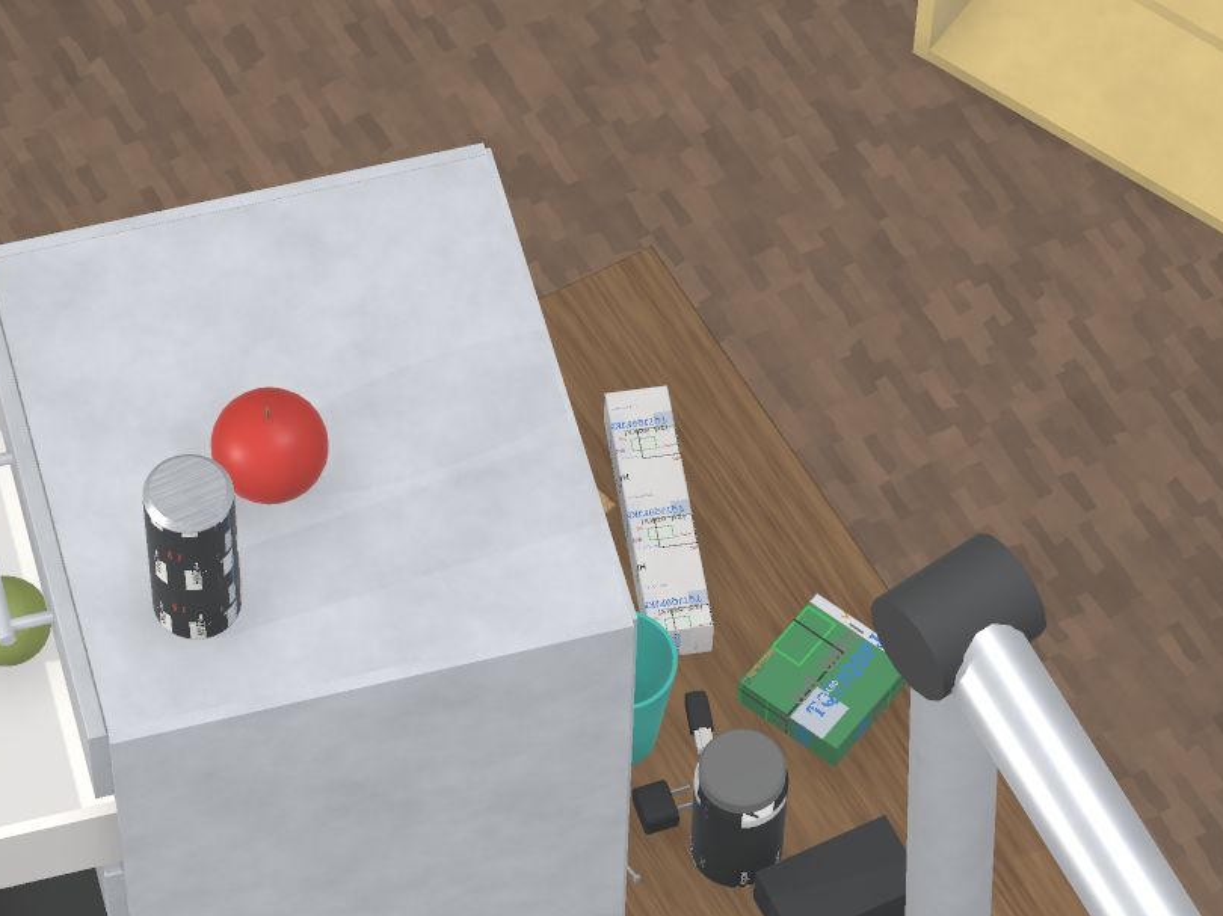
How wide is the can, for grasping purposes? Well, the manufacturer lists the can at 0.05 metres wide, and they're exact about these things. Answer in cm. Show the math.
Actual span = 5.0 cm (your figure)
There's nothing to calculate: the width is 5.0 cm.
